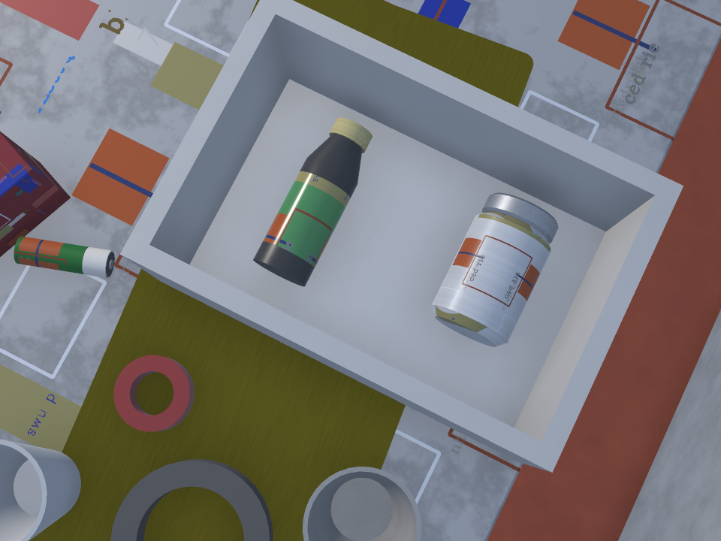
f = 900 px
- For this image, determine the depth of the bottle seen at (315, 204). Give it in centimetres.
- About 65.1 centimeters
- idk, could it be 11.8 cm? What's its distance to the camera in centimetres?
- About 65.1 centimeters
